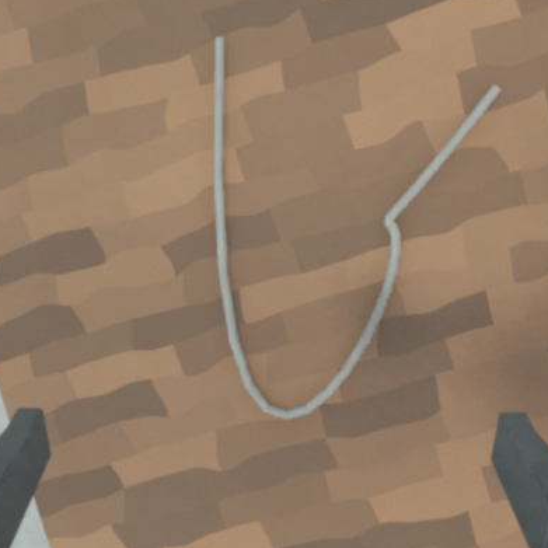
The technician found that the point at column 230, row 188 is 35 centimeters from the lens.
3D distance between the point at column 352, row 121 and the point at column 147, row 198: 12 centimeters
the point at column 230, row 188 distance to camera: 35 centimeters
